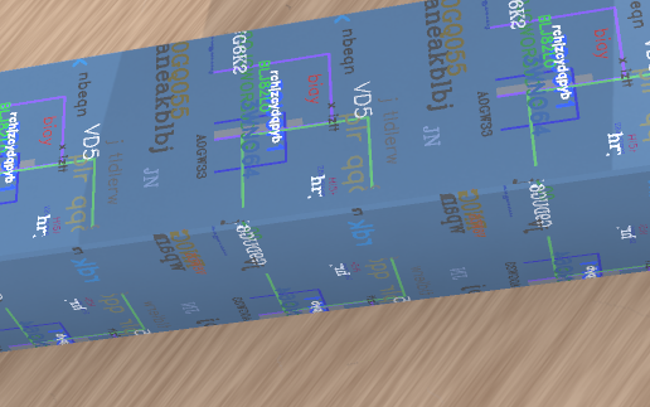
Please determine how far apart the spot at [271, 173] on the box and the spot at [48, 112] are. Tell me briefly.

approx 5.2 centimeters

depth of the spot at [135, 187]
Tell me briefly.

About 34.7 centimeters.

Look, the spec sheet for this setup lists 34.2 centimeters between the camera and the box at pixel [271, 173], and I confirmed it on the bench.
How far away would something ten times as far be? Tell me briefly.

That comes to 342 centimeters.

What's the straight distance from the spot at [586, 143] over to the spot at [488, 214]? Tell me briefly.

Straight line: 2.3 centimeters.

